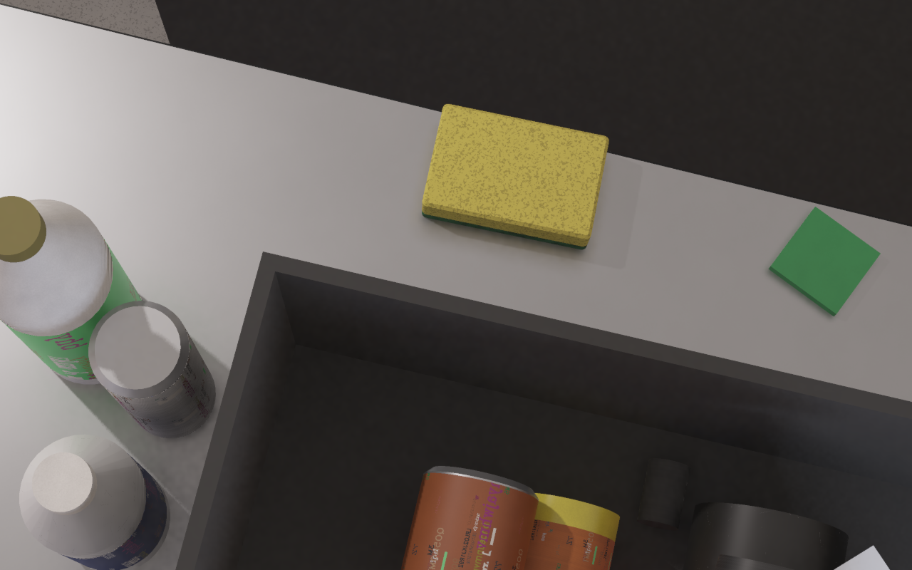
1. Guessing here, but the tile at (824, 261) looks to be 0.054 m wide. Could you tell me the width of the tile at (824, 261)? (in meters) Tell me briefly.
roughly 0.05 m
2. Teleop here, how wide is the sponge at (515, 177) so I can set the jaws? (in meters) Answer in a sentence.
I'd put it at 0.073 m.
